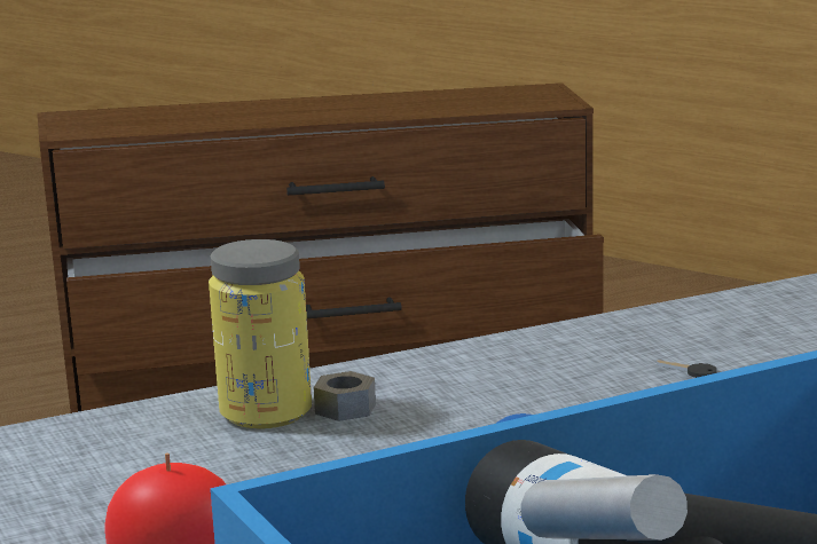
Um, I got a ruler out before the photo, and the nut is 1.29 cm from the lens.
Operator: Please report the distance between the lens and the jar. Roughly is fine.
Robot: About 1.25 m
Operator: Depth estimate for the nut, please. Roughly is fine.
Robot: I think there's been a mix-up: it looks like 1.29 m, not 1.29 cm.
